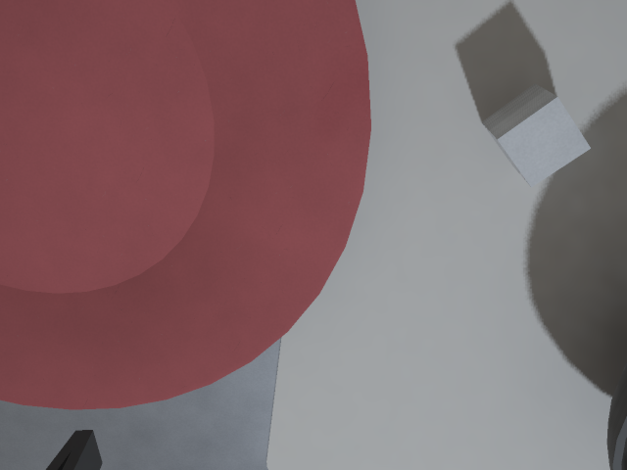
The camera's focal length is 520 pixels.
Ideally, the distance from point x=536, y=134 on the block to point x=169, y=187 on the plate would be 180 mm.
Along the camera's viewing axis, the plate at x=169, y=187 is 198 mm out.
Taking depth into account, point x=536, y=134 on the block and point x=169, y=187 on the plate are 129 mm apart.
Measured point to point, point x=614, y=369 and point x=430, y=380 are 80 mm apart.
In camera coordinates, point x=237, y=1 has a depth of 161 mm.
